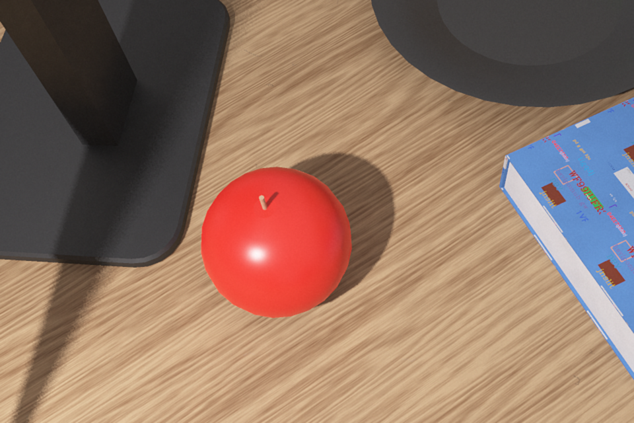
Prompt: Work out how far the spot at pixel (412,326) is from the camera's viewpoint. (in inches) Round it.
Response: The camera is 17 inches from the spot at pixel (412,326).

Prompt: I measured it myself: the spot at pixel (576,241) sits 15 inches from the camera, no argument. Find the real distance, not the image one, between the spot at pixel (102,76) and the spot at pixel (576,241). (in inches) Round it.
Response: 11 inches

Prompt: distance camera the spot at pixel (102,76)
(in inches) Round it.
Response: 18 inches from the camera.

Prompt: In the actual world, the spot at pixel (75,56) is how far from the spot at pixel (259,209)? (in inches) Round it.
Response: Straight line: 6 inches.

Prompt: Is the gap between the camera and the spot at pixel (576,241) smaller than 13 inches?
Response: No.

